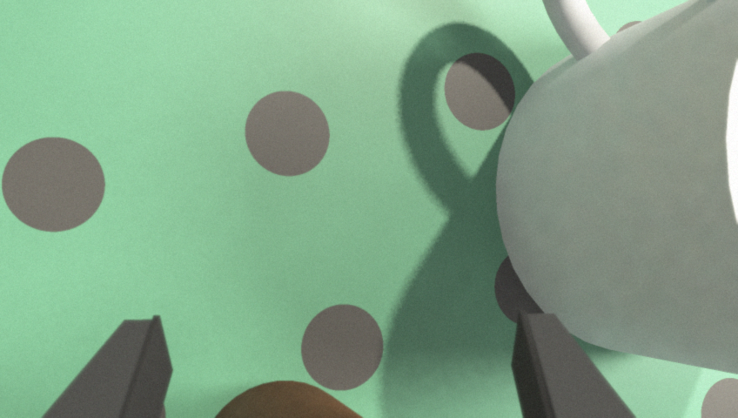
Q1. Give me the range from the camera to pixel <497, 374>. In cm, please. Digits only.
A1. 19.7

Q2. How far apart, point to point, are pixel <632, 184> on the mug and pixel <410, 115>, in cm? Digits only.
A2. 6.7

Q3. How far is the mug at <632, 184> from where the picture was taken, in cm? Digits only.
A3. 14.6

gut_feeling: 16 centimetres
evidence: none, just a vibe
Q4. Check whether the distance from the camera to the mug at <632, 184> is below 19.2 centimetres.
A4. Yes.

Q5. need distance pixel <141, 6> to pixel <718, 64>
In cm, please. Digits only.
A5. 12.7

